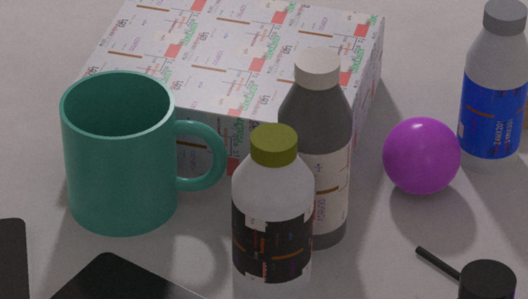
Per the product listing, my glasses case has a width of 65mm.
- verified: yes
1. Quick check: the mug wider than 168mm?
no
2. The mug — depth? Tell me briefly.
It's about 951mm away.
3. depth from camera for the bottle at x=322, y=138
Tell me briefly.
I'd estimate 919mm.
